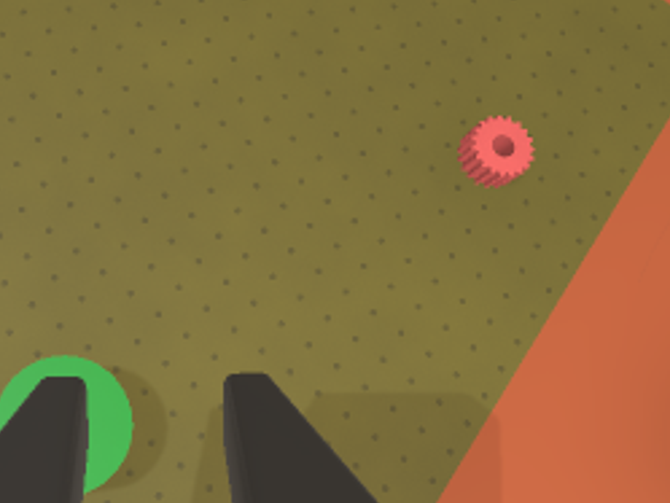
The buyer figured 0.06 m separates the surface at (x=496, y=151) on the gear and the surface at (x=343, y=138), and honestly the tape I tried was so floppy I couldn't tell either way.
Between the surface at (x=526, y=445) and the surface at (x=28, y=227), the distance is 0.17 m.
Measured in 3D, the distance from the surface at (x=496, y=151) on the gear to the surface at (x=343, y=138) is 0.05 m.
